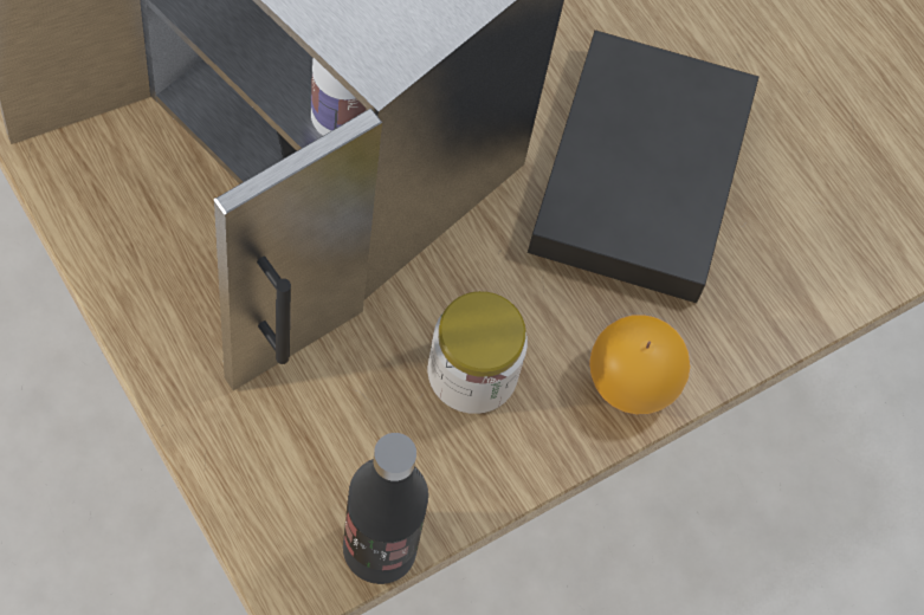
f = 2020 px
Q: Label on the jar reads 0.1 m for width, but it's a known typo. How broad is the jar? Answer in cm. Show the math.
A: Distance ≈ 161.1 cm
Endpoints: (432, 343), (522, 361)
Apparent size = √((522 - 432)² + (361 - 343)²) = 92 px
True size = distance · apparent size / focal length = 161.1 · 92 / 2020 = 7.3 cm
